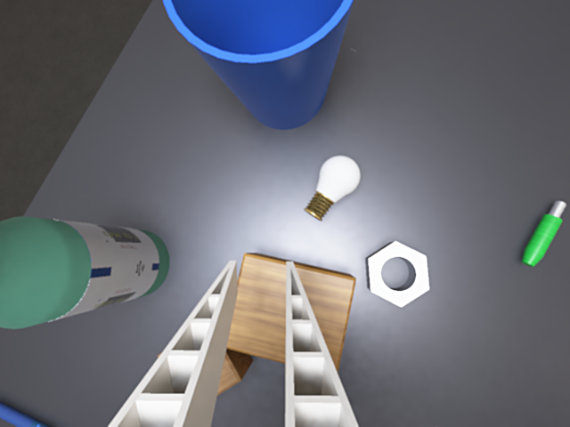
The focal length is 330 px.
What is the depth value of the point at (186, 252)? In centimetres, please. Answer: Somewhere near 22.1 cm.
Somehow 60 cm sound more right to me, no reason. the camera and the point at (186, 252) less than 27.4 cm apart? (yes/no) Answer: yes
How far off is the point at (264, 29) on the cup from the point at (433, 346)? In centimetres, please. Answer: About 21.9 cm.
